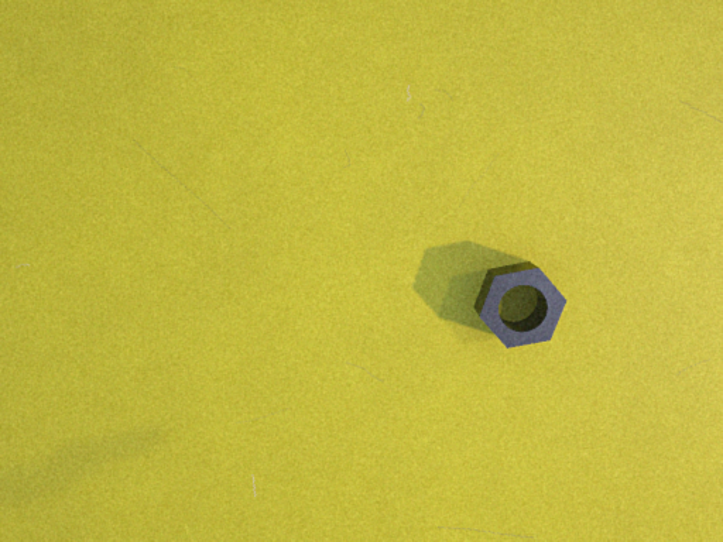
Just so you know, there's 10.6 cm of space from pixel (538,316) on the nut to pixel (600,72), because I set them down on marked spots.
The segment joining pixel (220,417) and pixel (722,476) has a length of 23.9 cm.
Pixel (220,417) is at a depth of 28.1 cm.
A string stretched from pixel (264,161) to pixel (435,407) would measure 13.7 cm.
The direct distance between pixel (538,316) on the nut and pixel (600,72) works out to 10.6 cm.
